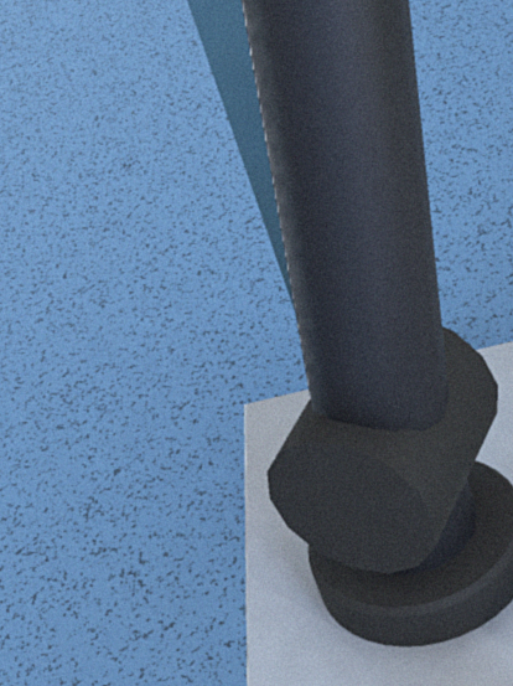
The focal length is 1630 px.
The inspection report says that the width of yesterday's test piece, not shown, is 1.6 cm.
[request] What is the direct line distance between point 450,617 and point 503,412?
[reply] Roughly 20.7 cm
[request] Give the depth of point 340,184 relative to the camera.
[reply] Roughly 82.2 cm
